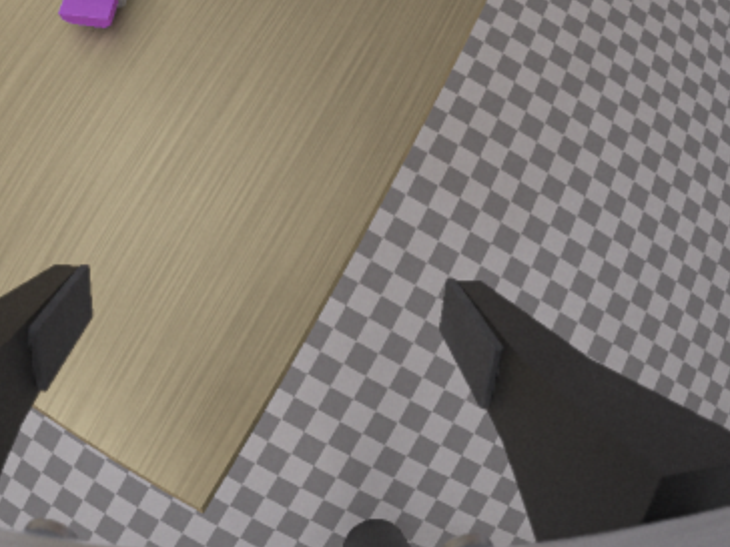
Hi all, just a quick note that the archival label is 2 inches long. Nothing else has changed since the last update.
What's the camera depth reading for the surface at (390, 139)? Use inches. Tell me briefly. I'd say 9 inches.
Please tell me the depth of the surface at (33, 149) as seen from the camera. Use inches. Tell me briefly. Somewhere near 8.1 inches.
